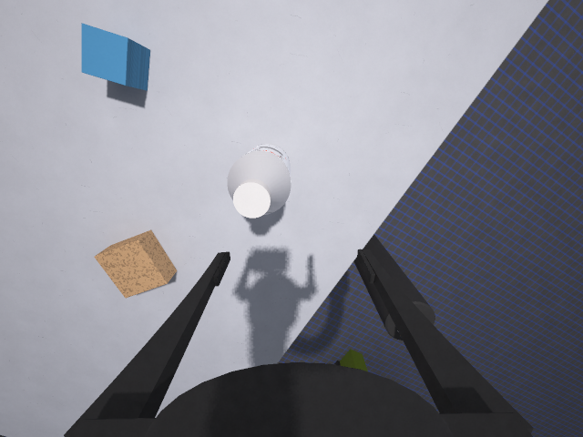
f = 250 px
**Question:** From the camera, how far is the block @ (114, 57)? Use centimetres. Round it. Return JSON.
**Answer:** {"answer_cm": 28}

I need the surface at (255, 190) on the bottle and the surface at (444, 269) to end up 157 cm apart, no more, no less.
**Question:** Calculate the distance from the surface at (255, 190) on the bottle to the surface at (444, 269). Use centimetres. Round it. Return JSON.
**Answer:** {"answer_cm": 145}

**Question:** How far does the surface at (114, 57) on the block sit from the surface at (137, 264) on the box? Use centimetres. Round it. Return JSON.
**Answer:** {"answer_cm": 27}

